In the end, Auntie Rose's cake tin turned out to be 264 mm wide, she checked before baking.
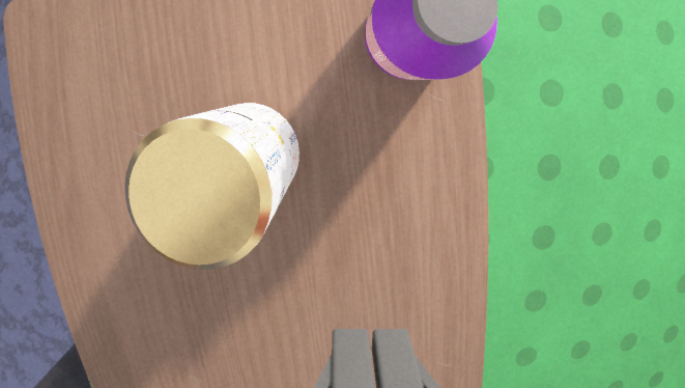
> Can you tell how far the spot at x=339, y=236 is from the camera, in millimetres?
312 mm.
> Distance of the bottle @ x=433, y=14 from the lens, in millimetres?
153 mm.
